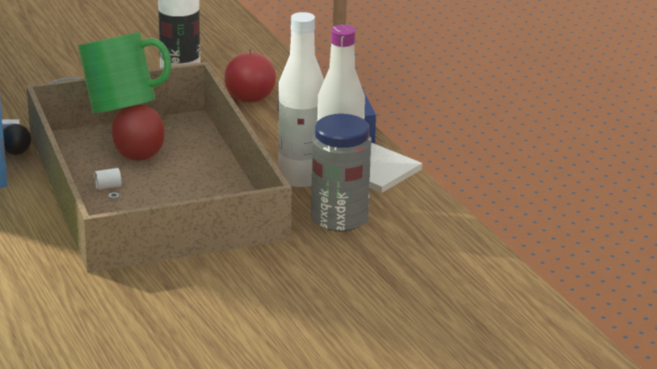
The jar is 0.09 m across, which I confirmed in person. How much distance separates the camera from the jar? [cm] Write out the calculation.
Physical size = 9.0 cm (as stated)
Edges: (312, 172), (369, 173)
Size in pixels = sqrt((369 - 312)**2 + (173 - 172)**2) = 57 px
Focal length ~ 1660 px
Distance from the camera = focal length * physical size / size in pixels = 1660 * 9.0 / 57 = 262.1 cm
